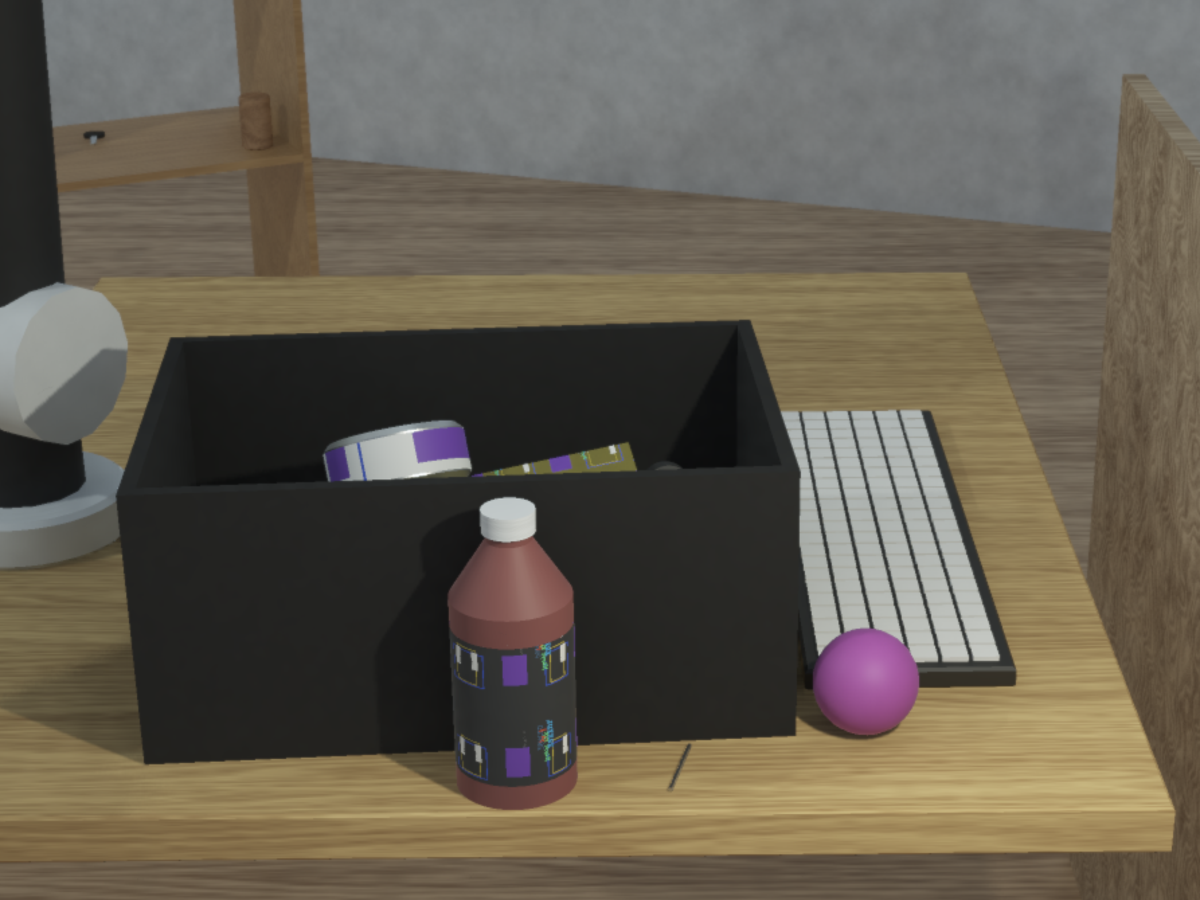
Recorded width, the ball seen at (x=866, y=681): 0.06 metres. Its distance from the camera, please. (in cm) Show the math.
Actual size = 6.0 cm (as stated)
Edge pixels: (813, 681), (918, 681)
Size in the image = 918 − 813 = 105 px
Focal length ≈ 2370 px
Depth = focal length × actual size / size in the image = 2370 × 6.0 / 105 = 135.4 cm
